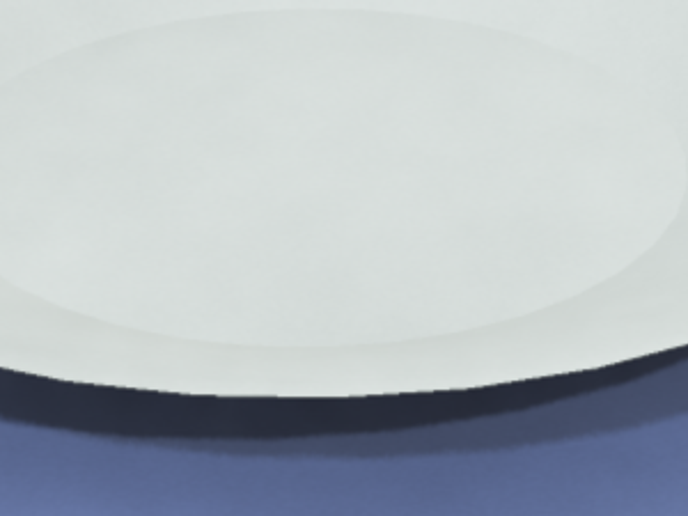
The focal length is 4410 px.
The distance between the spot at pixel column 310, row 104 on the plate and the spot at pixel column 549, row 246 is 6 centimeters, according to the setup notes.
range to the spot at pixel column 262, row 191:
67 centimeters
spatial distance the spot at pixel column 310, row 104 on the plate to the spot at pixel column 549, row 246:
6 centimeters
